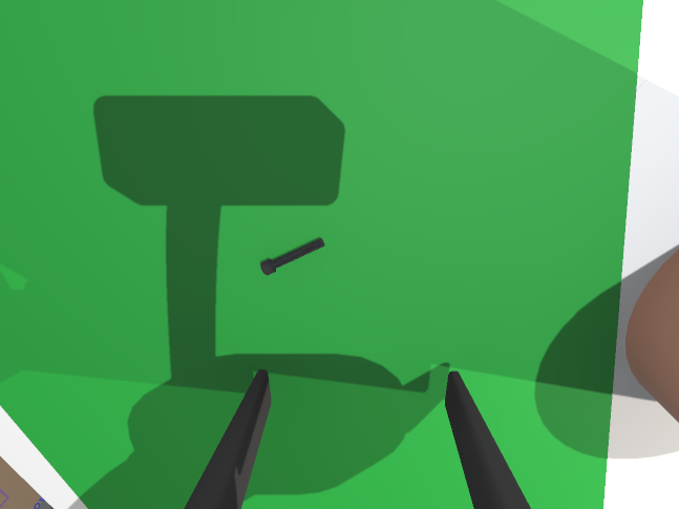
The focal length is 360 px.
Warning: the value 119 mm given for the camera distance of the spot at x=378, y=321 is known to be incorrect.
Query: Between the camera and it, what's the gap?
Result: Roughly 124 mm
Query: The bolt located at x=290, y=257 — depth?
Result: Roughly 111 mm
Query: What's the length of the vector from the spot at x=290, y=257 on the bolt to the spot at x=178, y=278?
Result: Roughly 39 mm
